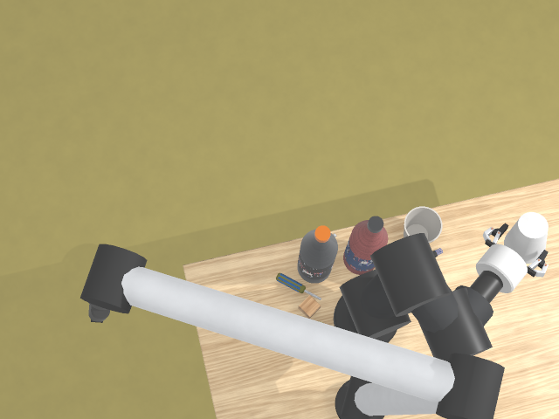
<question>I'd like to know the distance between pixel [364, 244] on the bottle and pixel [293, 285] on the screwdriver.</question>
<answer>Around 0.24 m, point to point.</answer>
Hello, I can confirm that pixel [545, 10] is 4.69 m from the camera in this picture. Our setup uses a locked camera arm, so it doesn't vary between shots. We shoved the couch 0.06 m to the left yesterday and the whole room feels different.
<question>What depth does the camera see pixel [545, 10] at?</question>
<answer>No need to estimate: it's 4.69 m.</answer>
